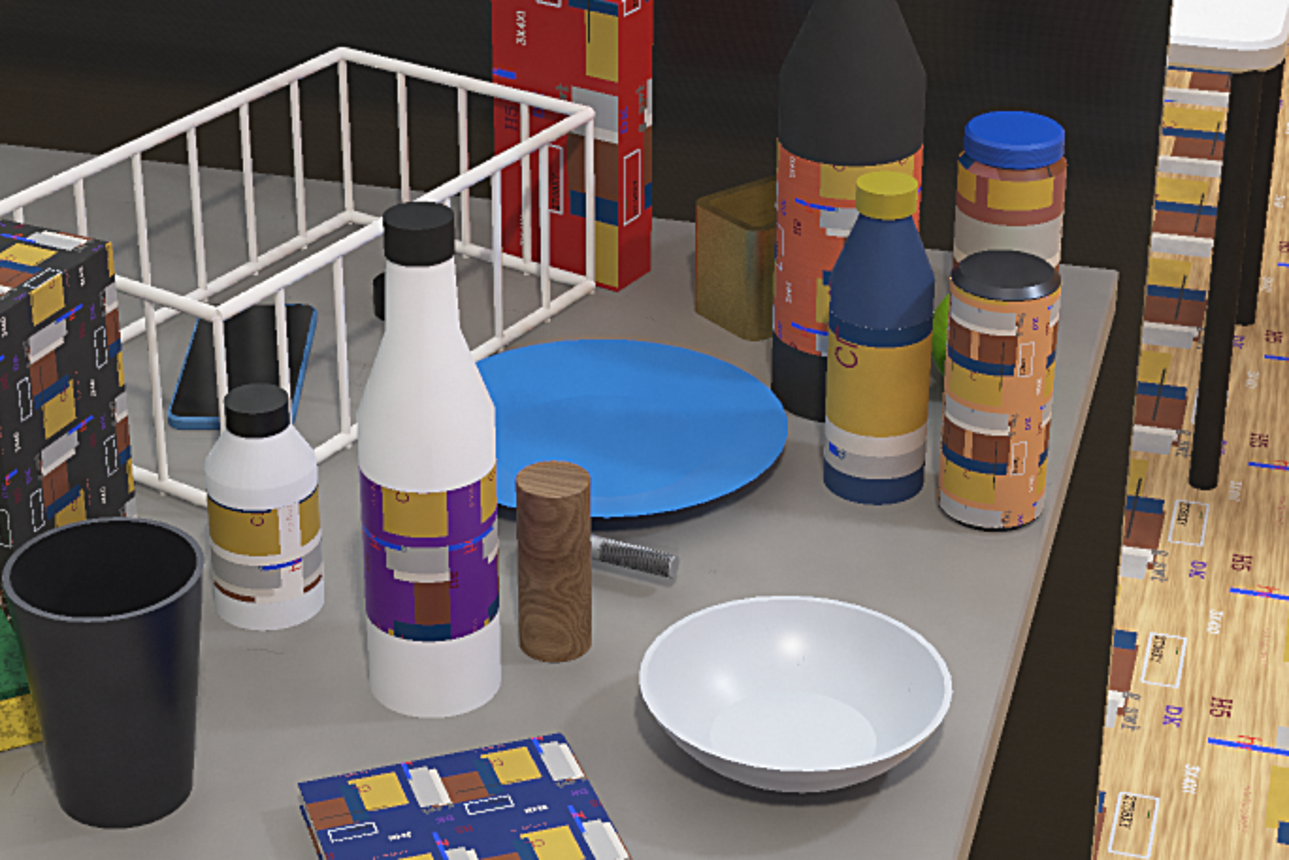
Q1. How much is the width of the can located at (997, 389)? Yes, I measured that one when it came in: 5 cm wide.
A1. 5 cm.

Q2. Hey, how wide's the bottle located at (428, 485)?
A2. 6 cm.

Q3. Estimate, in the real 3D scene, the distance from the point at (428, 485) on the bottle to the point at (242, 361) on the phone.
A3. 36 cm.

